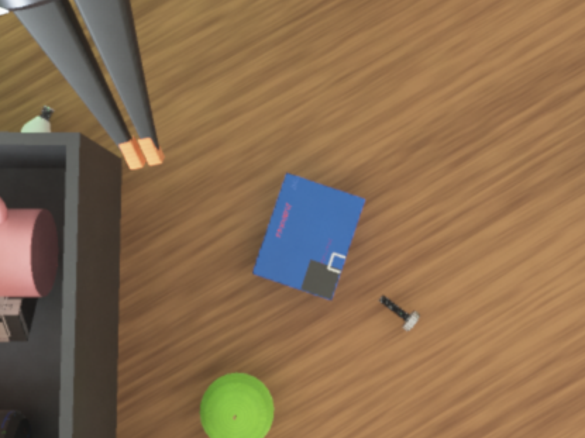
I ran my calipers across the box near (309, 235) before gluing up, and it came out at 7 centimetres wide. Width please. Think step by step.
Actual span = 7.0 cm (from the question)
No estimate is needed, so the answer is 7.0 cm.
